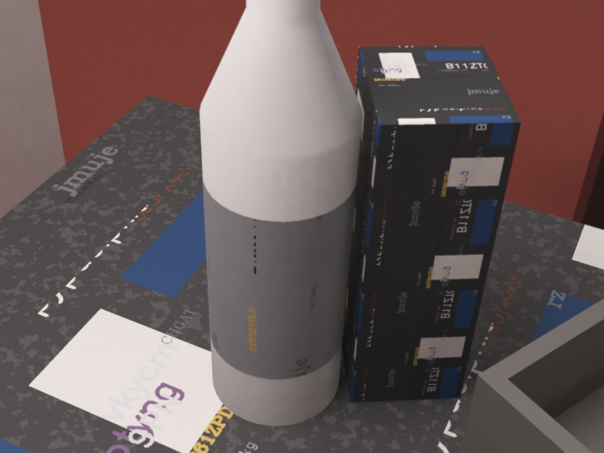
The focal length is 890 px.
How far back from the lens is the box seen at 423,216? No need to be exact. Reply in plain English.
Depth: 43 centimeters.
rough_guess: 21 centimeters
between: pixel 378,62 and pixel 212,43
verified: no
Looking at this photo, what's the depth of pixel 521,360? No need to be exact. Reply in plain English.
45 centimeters or so.
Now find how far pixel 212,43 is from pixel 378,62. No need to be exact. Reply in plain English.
Straight line: 238 centimeters.
